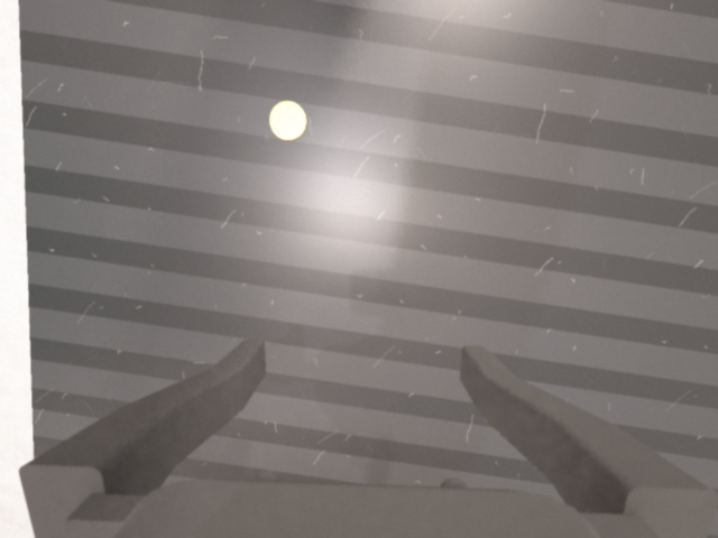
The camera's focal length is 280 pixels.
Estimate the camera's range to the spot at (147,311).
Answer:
The spot at (147,311) is at a depth of 0.19 m.
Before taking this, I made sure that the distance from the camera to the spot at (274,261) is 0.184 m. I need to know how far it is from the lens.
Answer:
The z-distance from the camera to the spot at (274,261) is 0.184 m.
